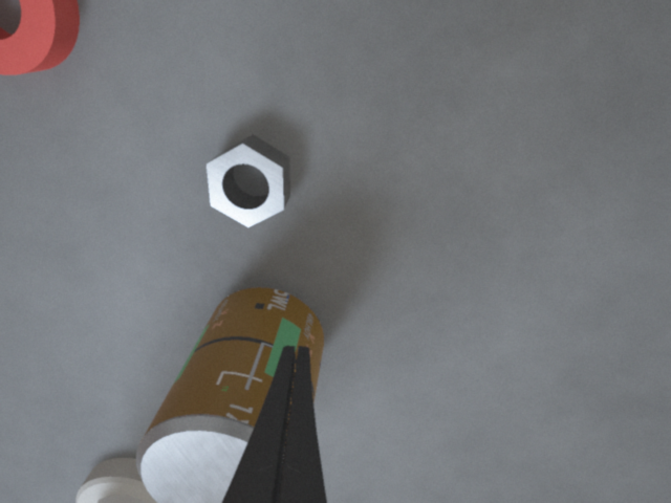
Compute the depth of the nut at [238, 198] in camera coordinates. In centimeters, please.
I'd say 24.6 centimetres.
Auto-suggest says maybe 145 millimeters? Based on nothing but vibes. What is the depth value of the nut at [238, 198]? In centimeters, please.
The depth is 24.6 centimetres.
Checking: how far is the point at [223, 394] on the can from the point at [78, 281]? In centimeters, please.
It's about 15.6 centimetres.
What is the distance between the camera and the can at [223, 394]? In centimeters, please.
The depth is 19.9 centimetres.
